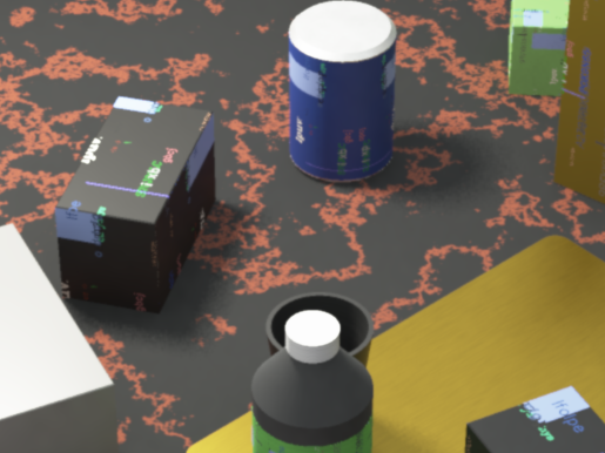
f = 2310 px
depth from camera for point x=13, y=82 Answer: 174 cm
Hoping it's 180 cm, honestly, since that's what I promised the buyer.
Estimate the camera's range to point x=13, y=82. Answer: 174 cm
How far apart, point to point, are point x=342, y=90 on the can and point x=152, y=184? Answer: 16 cm
